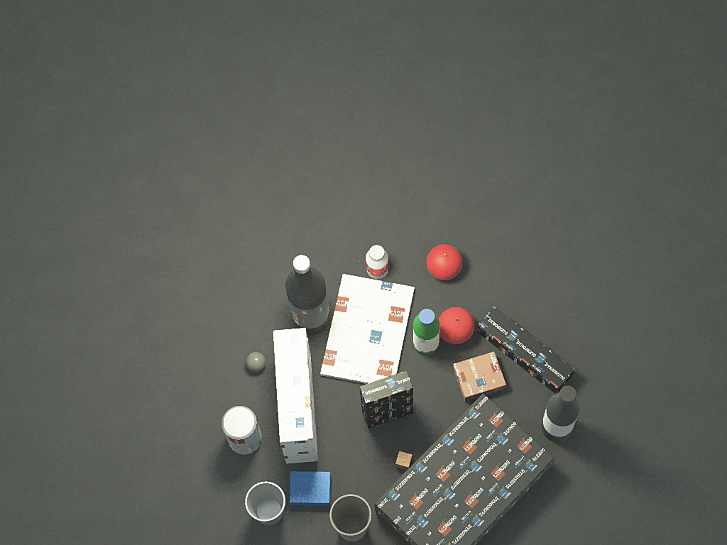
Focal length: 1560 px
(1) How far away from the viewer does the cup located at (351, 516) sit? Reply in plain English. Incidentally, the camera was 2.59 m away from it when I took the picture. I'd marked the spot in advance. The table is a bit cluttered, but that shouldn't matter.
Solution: Depth: 2.59 m.
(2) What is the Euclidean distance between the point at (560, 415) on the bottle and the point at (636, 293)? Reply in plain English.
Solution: 0.33 m
